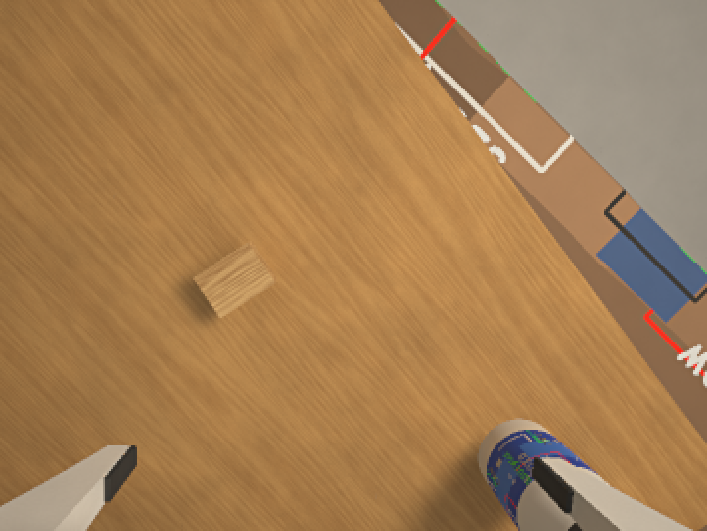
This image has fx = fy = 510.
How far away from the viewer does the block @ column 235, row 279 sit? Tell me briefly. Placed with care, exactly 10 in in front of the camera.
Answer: That's 10 in.
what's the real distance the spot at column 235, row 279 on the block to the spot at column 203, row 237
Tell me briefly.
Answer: 1.3 in
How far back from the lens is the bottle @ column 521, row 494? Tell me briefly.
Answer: The depth is 9.2 in.
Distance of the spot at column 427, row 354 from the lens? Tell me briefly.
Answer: 11.1 in.
